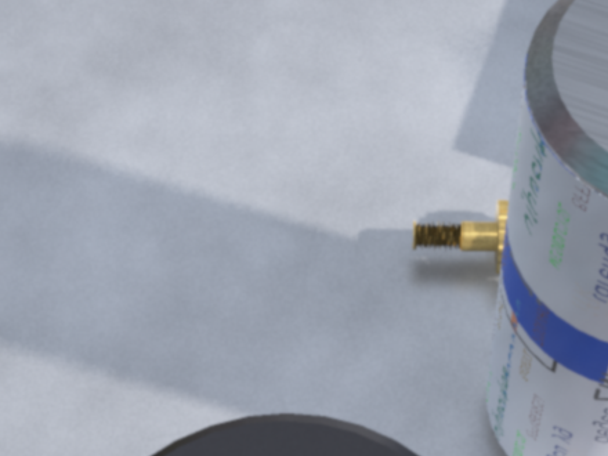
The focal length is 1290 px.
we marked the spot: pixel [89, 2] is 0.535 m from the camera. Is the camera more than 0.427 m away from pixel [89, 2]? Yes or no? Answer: yes
